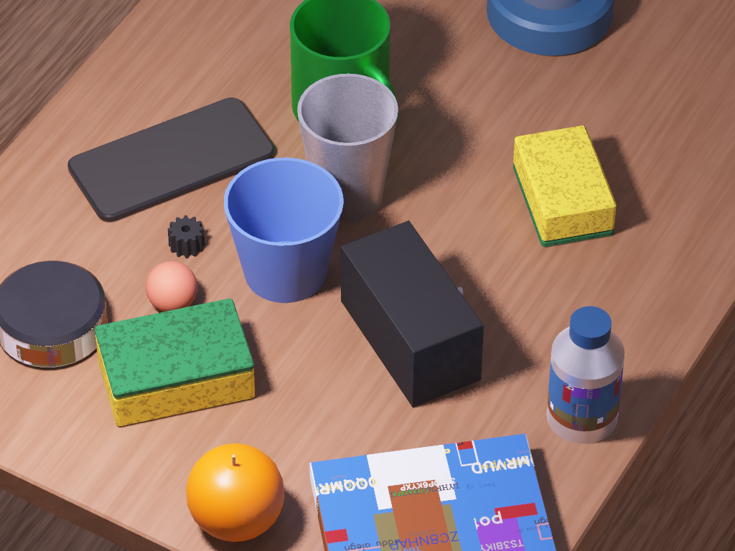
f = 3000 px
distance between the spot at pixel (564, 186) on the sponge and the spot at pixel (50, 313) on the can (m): 0.41
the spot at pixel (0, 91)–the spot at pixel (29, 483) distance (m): 1.21
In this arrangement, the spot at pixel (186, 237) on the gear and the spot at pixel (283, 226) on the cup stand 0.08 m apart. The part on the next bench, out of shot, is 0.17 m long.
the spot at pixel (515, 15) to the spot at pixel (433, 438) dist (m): 0.44
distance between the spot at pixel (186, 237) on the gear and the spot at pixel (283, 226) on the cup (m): 0.08
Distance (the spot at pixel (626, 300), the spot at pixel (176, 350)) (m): 0.37
